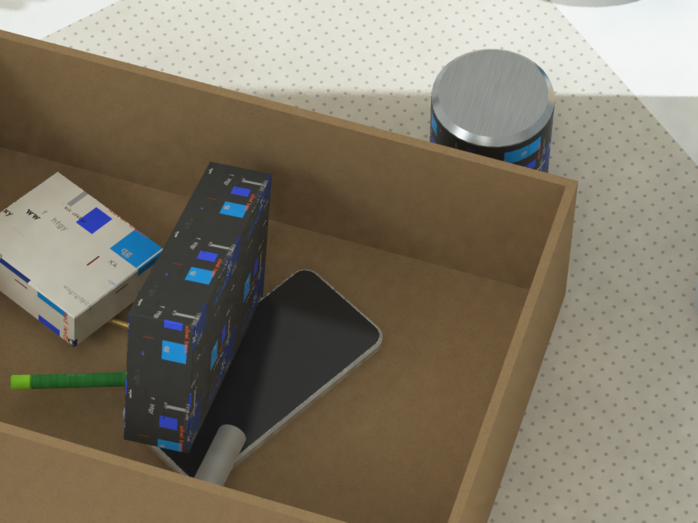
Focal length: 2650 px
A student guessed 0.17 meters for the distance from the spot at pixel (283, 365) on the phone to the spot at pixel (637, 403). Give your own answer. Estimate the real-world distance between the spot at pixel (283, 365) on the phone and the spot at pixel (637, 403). Around 0.21 meters
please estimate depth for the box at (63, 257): Around 1.61 meters
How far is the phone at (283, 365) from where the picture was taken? Around 1.6 meters
